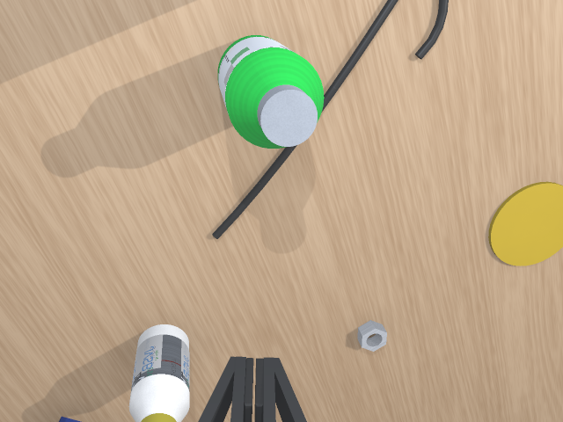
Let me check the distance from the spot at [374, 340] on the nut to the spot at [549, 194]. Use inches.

Straight line: 8.6 inches.

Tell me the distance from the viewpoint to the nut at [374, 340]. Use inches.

19.6 inches or so.

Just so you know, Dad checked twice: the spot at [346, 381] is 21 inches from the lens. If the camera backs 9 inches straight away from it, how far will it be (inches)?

It works out to 30 inches.

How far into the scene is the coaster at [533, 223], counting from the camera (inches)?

18.9 inches from the camera.

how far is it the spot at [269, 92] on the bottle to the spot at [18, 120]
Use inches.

Straight line: 8.7 inches.

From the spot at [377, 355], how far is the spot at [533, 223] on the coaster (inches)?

I get 8.1 inches.

